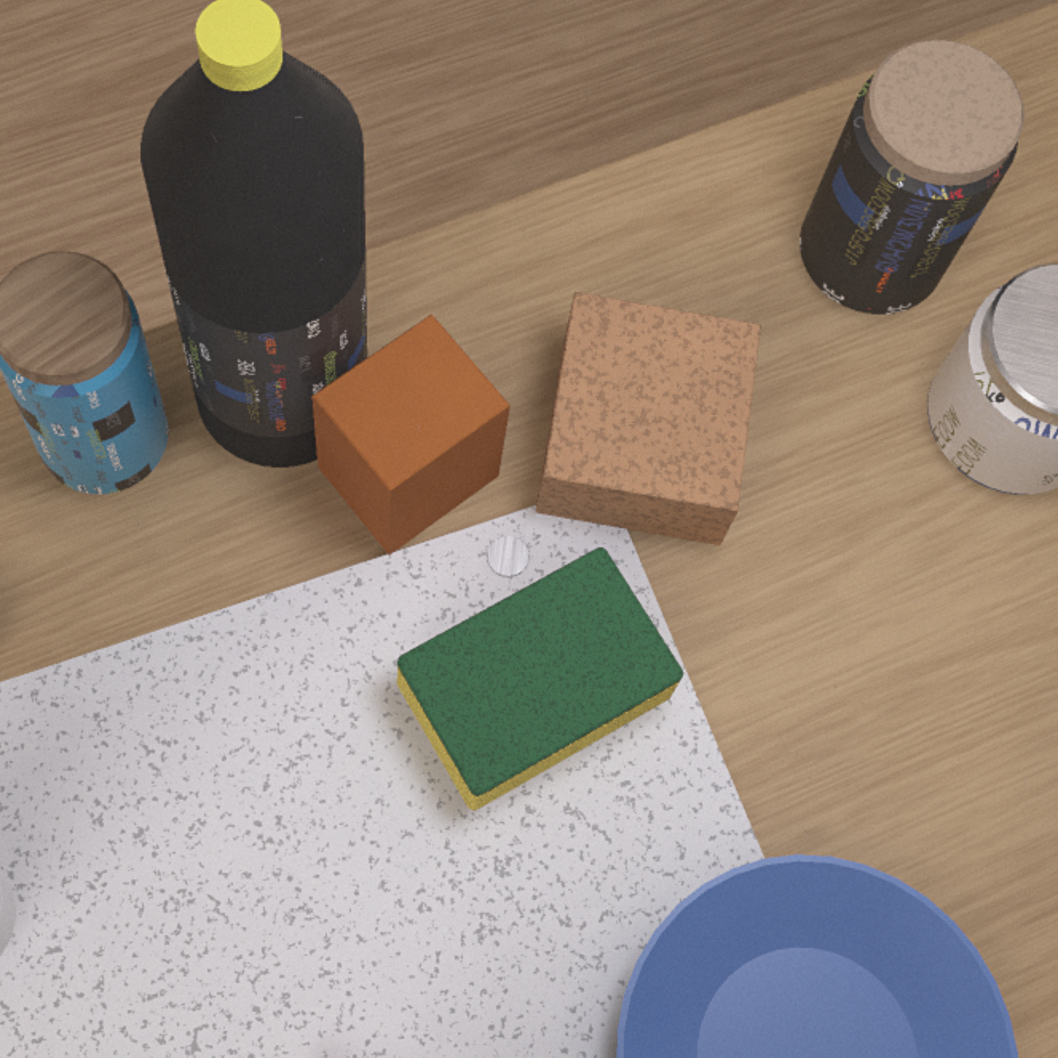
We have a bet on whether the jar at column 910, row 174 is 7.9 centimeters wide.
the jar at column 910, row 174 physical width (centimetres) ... 7.5
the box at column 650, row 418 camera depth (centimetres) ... 88.2
